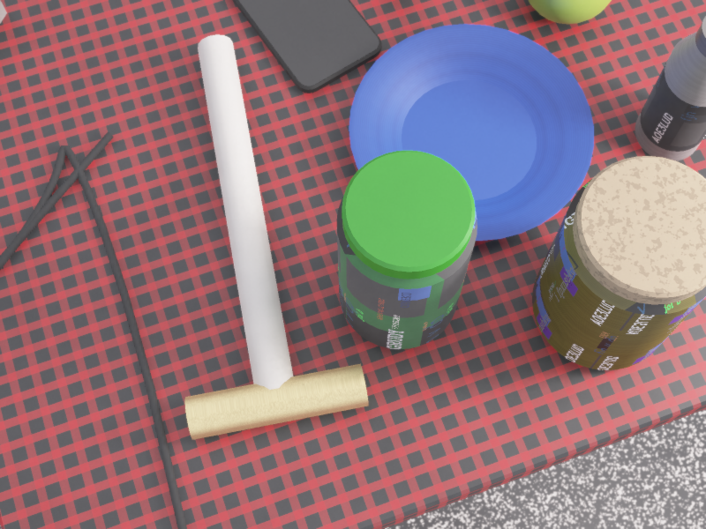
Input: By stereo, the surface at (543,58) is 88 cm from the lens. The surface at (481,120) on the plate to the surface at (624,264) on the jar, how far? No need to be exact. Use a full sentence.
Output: Between the surface at (481,120) on the plate and the surface at (624,264) on the jar, the distance is 26 cm.
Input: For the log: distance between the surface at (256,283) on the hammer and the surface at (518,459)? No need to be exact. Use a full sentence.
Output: From the surface at (256,283) on the hammer to the surface at (518,459) it is 24 cm.
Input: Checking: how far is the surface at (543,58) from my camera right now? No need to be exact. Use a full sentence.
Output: Seen from the camera, the surface at (543,58) lies at a depth of 88 cm.
